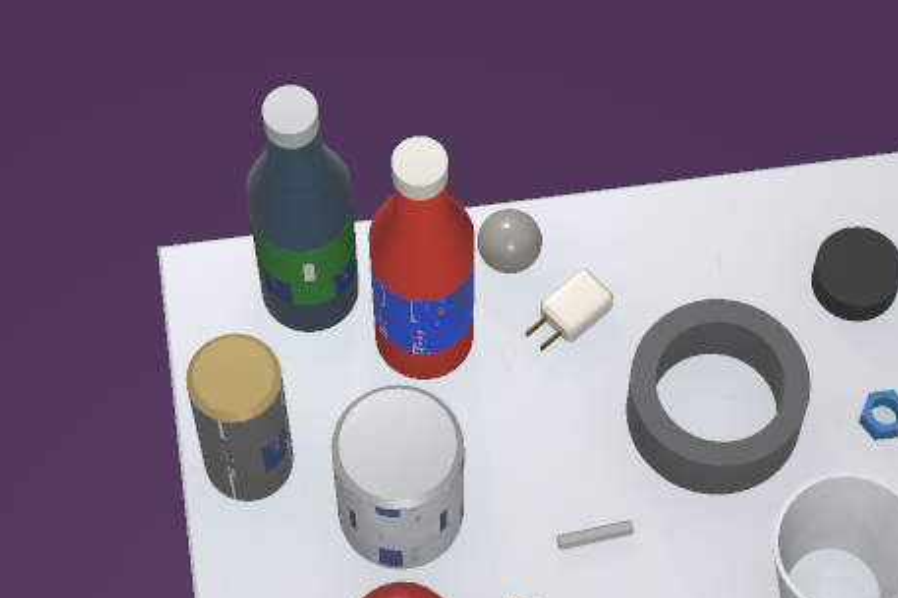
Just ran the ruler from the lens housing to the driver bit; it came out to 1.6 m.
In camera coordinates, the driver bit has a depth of 1.6 m.
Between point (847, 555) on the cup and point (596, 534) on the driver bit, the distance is 0.14 m.
